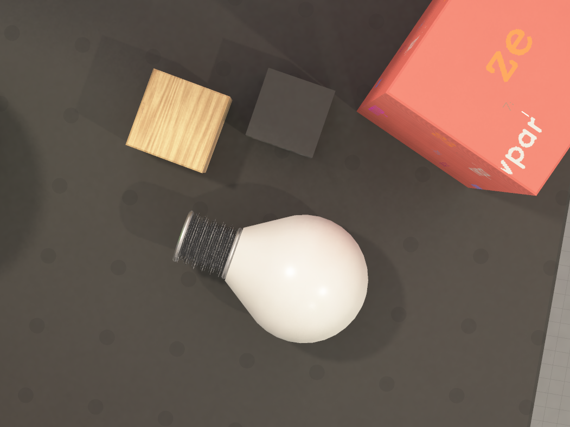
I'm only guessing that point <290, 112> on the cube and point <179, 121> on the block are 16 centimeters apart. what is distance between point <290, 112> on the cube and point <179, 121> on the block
5.1 centimeters
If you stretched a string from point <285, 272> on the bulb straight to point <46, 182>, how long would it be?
13.4 centimeters
